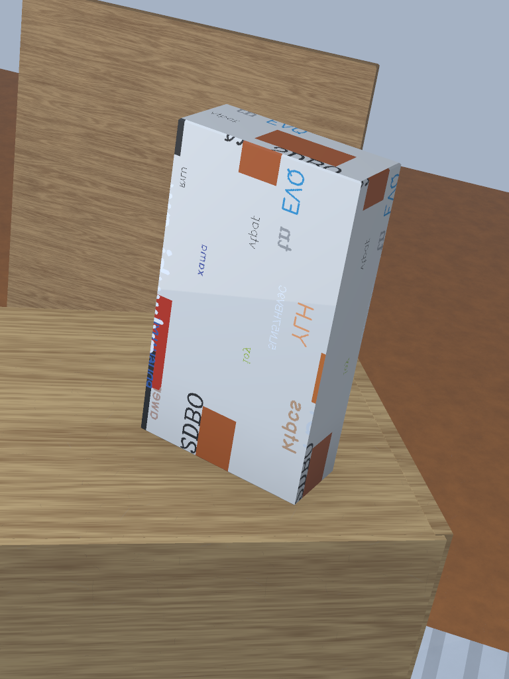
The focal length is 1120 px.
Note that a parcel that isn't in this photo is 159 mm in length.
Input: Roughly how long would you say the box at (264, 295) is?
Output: roughly 164 mm
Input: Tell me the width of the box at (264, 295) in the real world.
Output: roughly 97 mm
